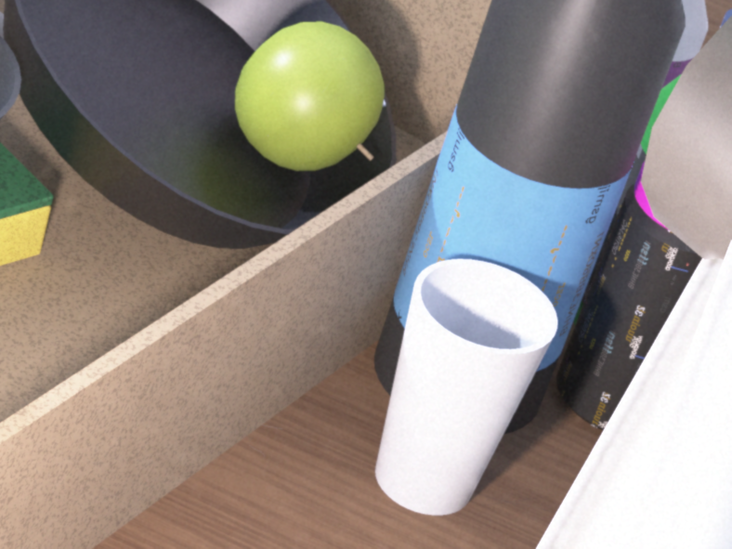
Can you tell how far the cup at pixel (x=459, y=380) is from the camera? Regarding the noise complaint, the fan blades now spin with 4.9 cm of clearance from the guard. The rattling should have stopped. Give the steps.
Actual size ≈ 5.9 cm
Edge pixels: (398, 359), (512, 416)
Size in pixels = √((512 − 398)² + (416 − 359)²) = 127 px
Focal length ≈ 2830 px
Distance from the camera = focal length × actual size / size in pixels = 2830 × 5.9 / 127 = 131.5 cm
